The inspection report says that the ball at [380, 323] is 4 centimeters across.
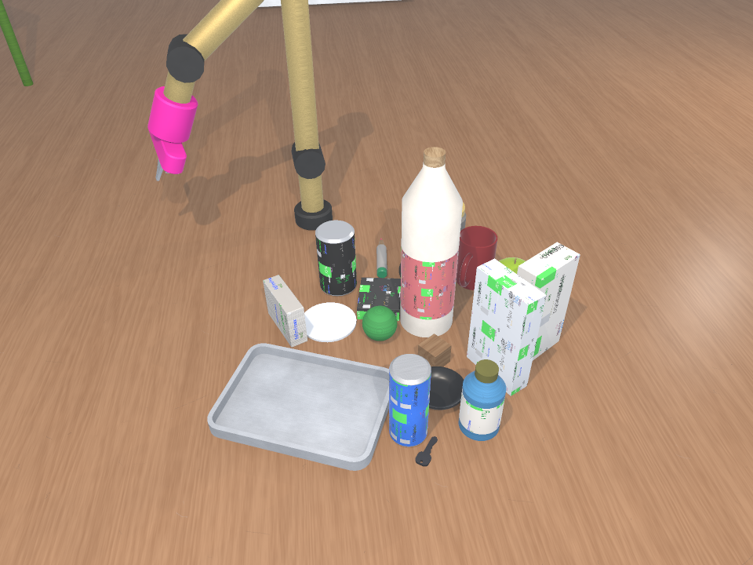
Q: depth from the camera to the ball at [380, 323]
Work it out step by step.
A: Actual size ≈ 4.0 cm, as given
Edges: (362, 323), (396, 323)
Size in pixels = 396 - 362 = 34 px
Focal length ≈ 610 px
Depth = focal length × actual size / size in pixels = 610 × 4.0 / 34 = 71.8 cm
